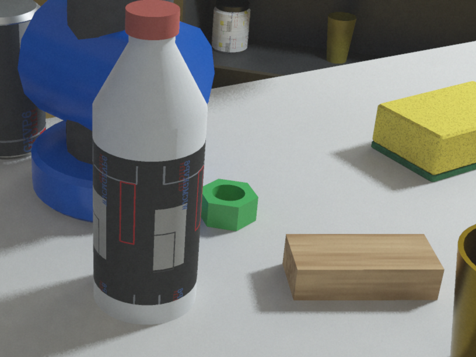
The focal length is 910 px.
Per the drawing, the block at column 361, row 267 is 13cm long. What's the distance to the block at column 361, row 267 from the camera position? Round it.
75cm
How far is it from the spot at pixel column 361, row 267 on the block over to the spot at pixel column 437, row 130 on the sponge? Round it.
25cm
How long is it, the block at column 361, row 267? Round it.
13cm
